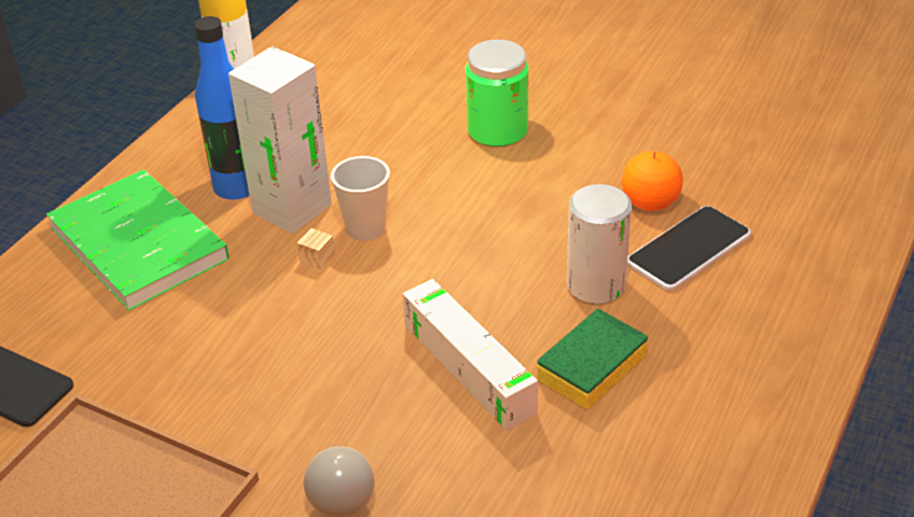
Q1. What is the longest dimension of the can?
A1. 5.2 in

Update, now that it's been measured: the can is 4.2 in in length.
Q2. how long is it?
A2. 4.2 in

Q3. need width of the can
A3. 2 in

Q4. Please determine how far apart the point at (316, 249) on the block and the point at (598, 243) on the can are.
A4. 10.3 in

